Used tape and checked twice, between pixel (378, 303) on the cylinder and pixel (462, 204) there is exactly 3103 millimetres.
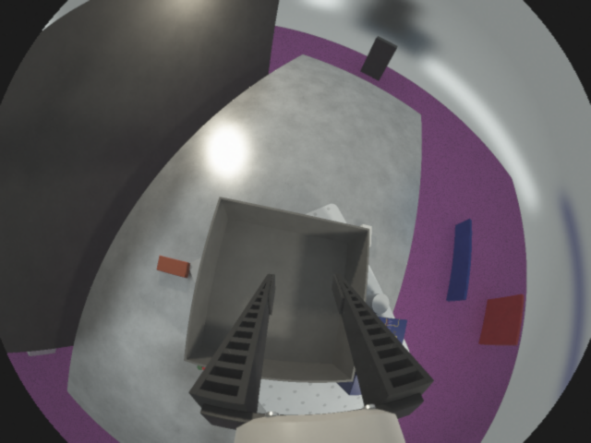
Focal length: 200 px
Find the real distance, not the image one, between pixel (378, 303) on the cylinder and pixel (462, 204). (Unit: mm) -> 3103 millimetres
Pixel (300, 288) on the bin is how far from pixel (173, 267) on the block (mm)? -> approximately 288 millimetres
